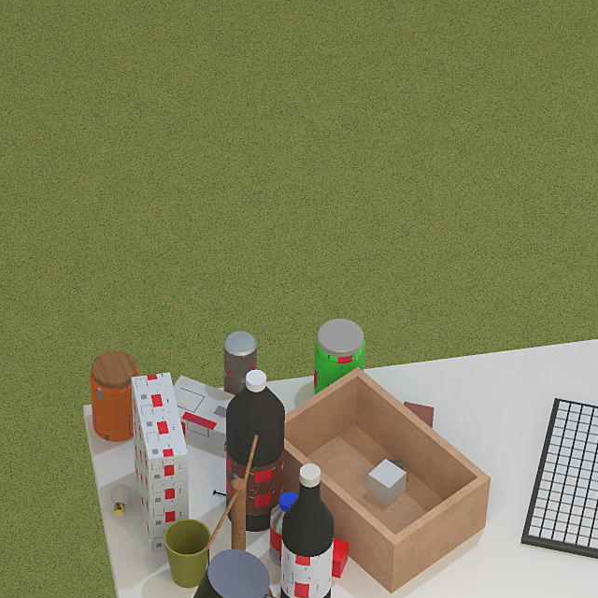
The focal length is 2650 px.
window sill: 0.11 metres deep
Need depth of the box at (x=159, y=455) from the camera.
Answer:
3.9 metres
